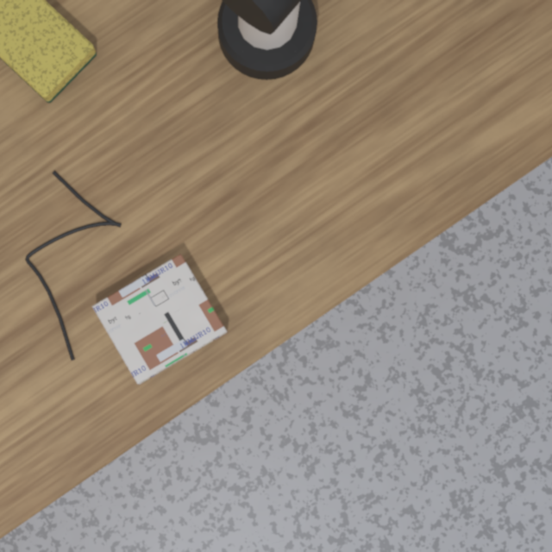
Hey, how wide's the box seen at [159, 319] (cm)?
8.2 cm
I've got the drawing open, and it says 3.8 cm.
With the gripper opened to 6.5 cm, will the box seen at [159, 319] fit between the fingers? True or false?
true
